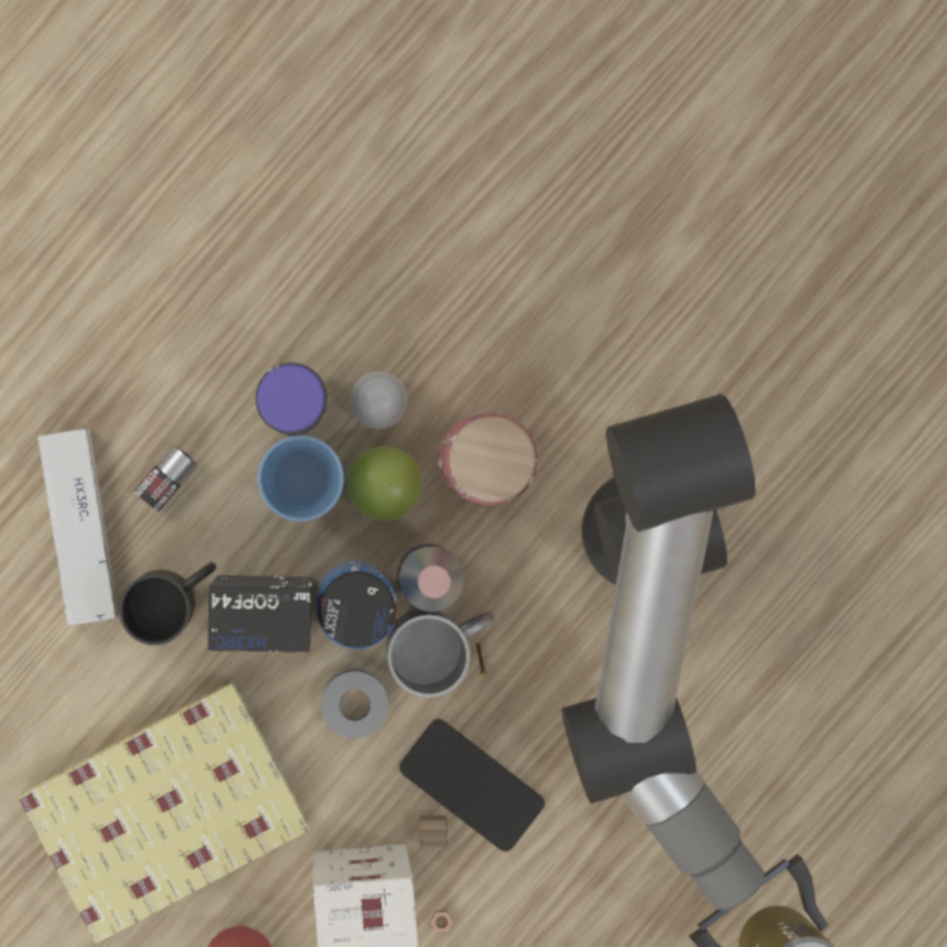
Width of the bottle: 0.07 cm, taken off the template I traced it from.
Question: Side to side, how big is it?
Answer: I think there's been a mix-up: it looks like 0.07m, not 0.07 cm.

